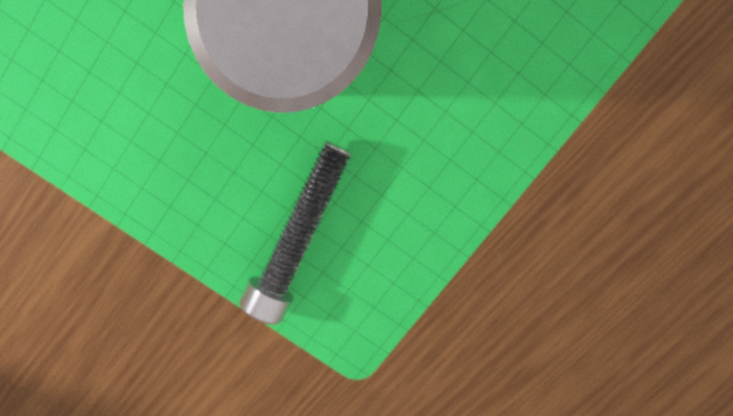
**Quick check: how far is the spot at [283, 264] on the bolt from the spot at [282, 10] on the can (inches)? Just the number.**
6.2

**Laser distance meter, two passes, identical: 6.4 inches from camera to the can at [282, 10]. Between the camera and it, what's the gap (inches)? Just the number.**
6.4

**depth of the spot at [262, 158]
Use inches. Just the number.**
12

